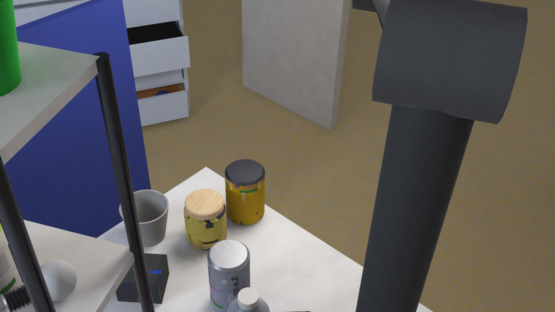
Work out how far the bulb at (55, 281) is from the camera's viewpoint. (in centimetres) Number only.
61.8
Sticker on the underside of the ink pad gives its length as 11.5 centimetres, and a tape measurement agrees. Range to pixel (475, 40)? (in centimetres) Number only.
36.8
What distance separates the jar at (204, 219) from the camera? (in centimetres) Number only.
101.3
